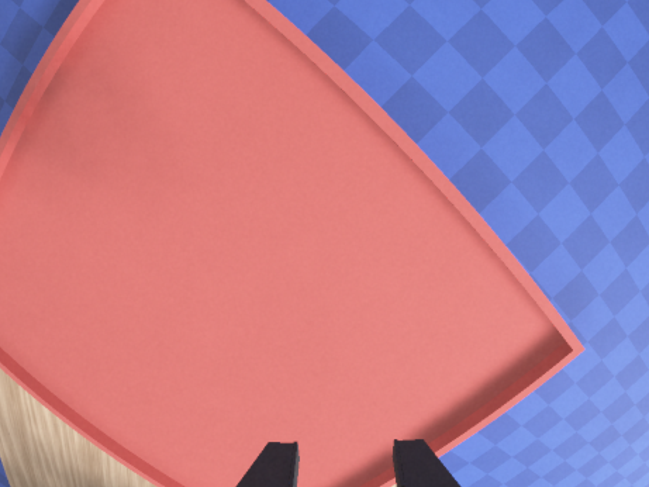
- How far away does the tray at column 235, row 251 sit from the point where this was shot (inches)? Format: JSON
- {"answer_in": 6}
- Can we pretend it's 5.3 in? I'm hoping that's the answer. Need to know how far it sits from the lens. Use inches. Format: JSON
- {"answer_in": 6}
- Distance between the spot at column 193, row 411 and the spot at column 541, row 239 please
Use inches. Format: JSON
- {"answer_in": 6.6}
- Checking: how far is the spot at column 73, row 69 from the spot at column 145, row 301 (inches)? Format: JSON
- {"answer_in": 3.7}
